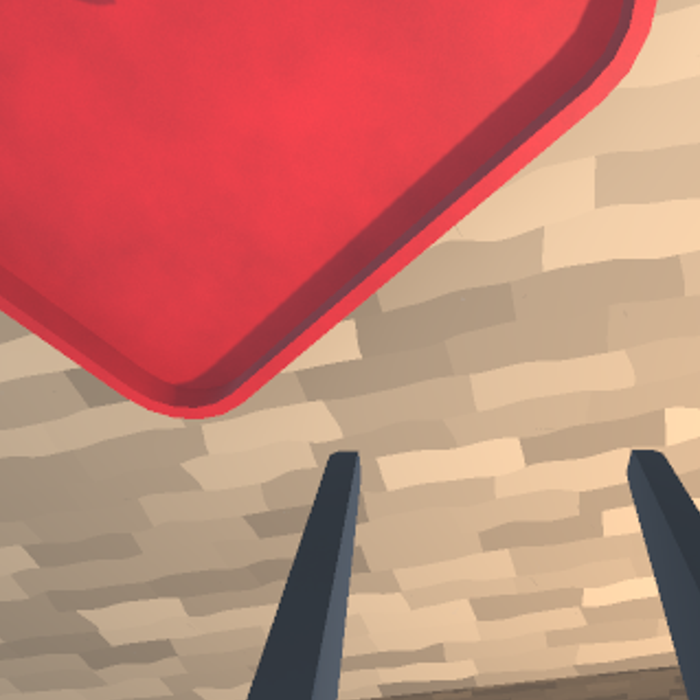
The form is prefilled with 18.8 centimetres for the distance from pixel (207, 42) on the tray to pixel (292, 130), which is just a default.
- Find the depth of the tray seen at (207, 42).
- 21.5 centimetres or so.
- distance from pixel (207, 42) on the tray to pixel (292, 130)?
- Roughly 3.6 centimetres in a straight line.
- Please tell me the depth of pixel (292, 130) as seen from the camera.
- Approximately 22.5 centimetres.
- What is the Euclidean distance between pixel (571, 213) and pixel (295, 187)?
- roughly 10.3 centimetres
